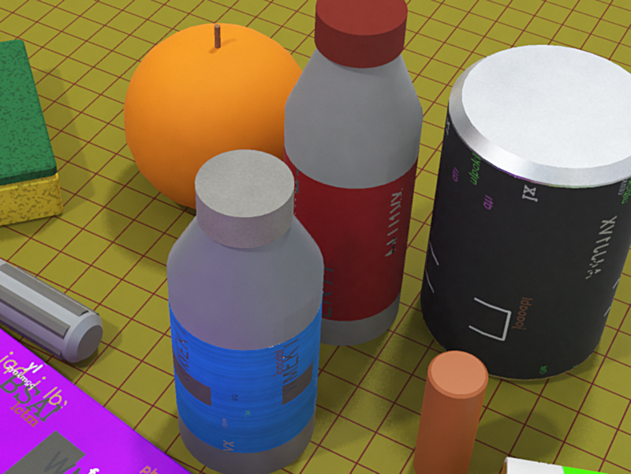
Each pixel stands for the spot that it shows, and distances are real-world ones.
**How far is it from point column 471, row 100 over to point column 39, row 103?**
They're about 210 millimeters apart.

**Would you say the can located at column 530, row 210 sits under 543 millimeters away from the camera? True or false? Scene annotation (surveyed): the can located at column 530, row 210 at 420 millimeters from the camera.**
true

